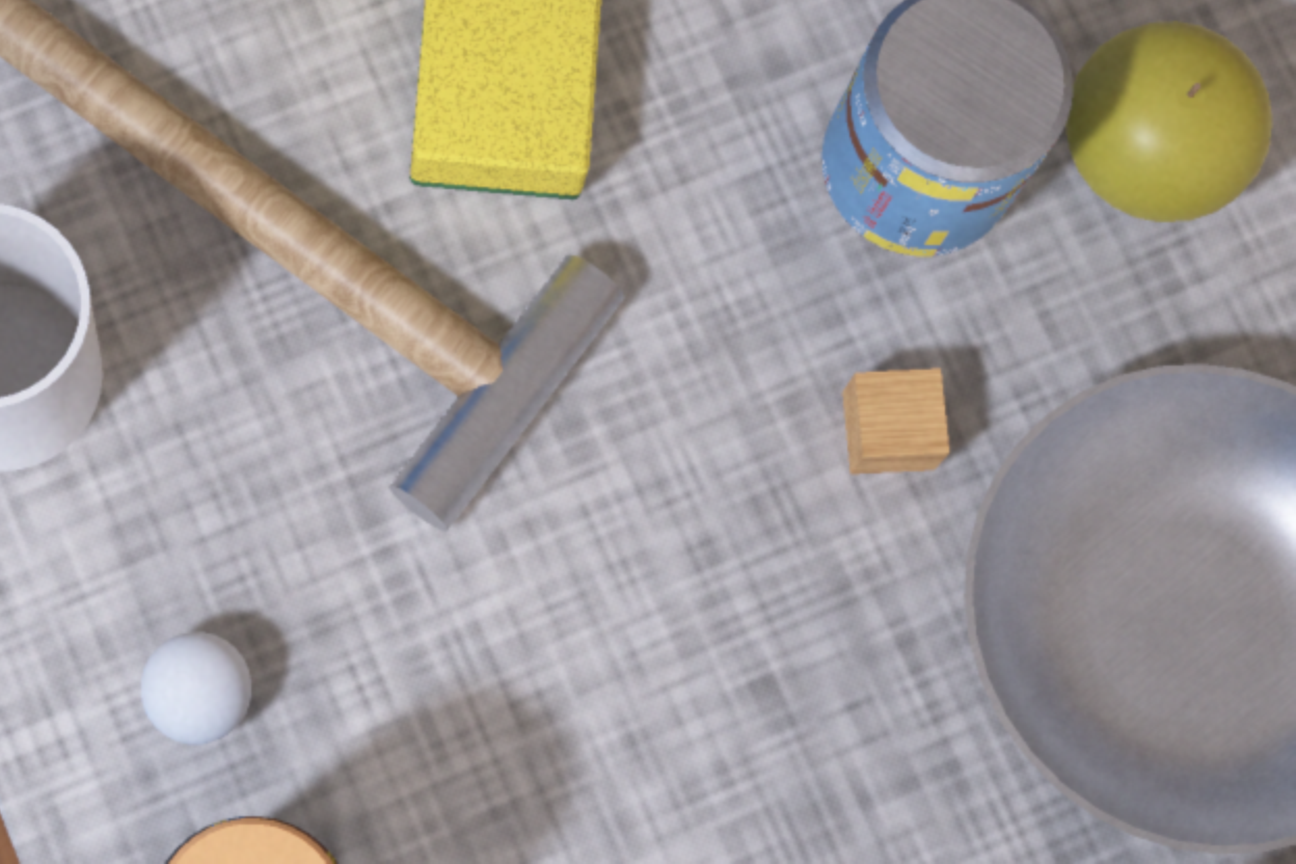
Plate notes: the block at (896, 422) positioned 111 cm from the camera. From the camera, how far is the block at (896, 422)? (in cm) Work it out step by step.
Depth ≈ 111.0 cm, as given
So the depth is 111.0 cm.
